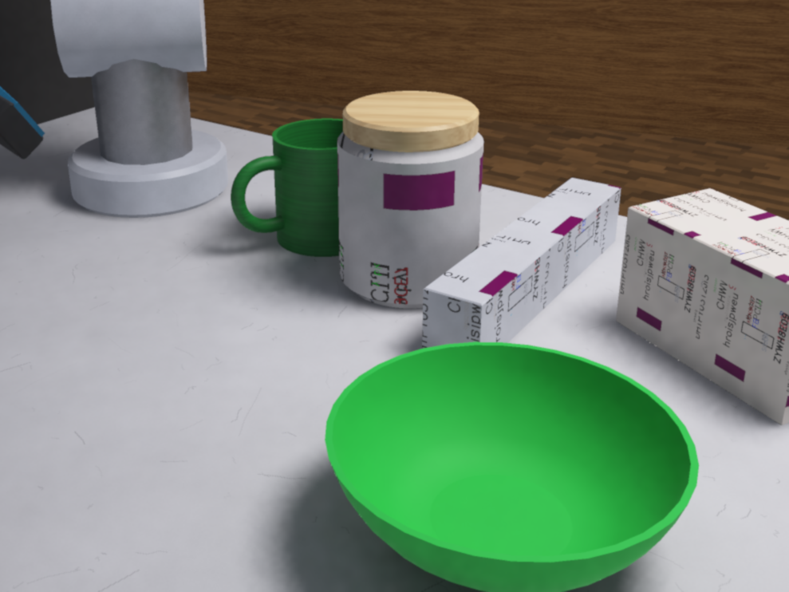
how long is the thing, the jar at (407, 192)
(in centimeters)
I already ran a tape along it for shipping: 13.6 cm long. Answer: 13.6 cm
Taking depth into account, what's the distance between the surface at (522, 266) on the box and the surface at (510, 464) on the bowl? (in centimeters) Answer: 14.1 cm
